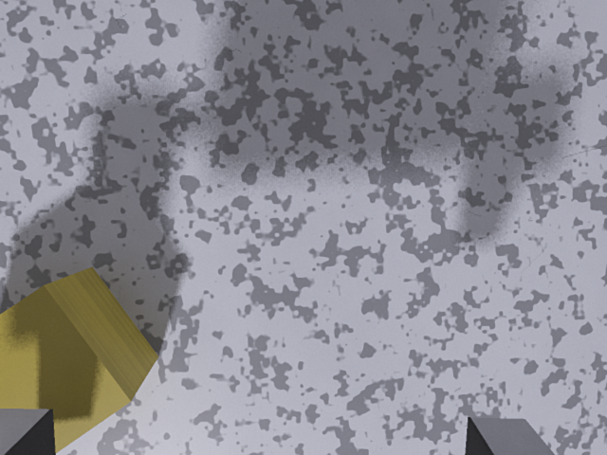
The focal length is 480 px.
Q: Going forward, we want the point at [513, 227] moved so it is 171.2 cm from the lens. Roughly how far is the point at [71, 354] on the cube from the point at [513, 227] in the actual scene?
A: Approx. 16.7 cm.
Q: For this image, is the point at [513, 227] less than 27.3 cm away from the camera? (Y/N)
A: Y.
